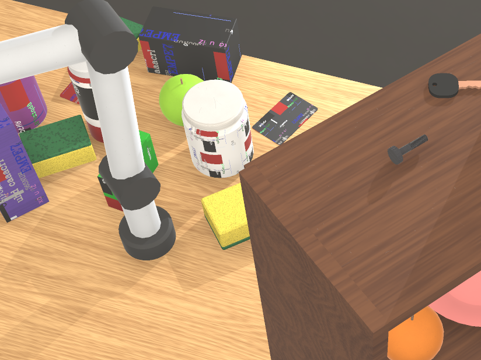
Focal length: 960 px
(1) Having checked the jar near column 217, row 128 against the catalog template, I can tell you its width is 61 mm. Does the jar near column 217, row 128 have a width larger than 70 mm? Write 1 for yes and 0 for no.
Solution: 0
